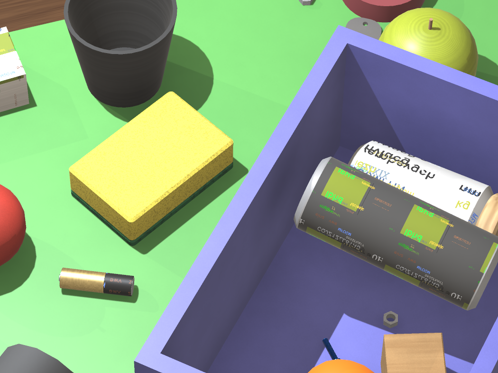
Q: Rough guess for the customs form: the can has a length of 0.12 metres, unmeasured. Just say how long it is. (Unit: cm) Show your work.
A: Depth ≈ 147.4 cm
Opposite edges: (306, 188), (490, 277)
Span in the image = √((490 - 306)² + (277 - 188)²) = 204 px
Focal length ≈ 2260 px
Physical span = depth · span in the image / focal length = 147.4 · 204 / 2260 = 13.3 cm
